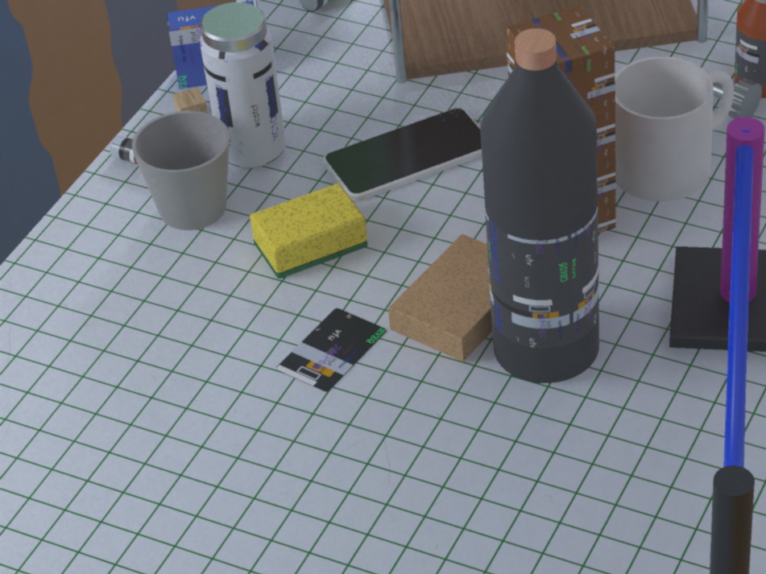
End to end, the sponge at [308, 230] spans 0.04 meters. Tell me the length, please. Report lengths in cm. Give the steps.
True span ≈ 4.0 cm (from the question)
No estimate is needed, so the answer is 4.0 cm.
